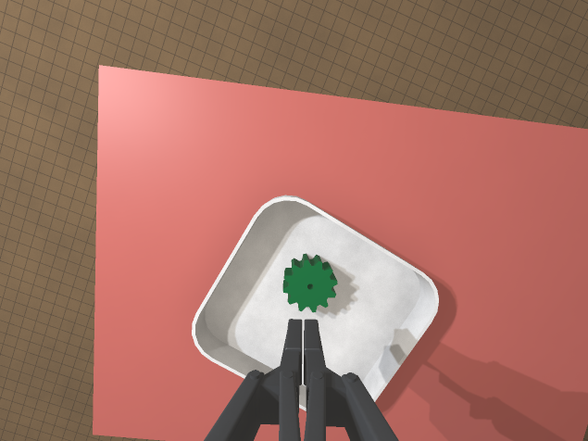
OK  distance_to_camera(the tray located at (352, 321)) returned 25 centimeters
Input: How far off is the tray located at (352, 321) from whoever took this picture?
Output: 25 centimeters
